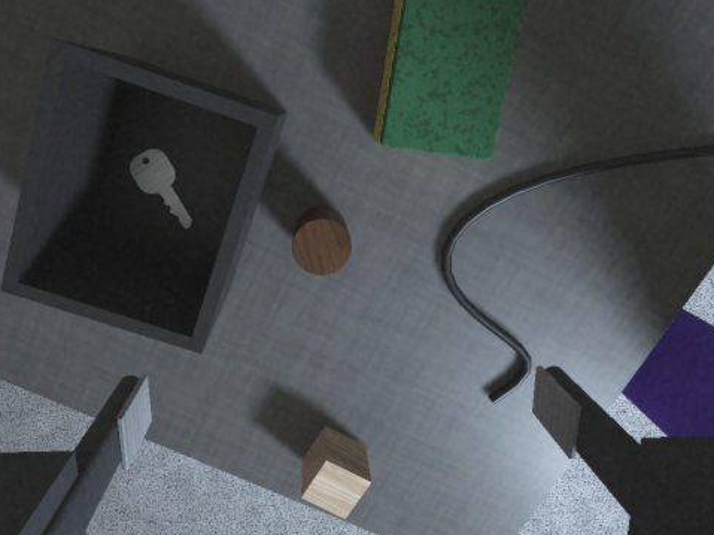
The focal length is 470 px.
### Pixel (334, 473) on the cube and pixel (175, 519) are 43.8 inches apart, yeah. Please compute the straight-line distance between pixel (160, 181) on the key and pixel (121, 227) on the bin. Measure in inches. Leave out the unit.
1.5

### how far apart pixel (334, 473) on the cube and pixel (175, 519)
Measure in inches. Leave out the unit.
43.8

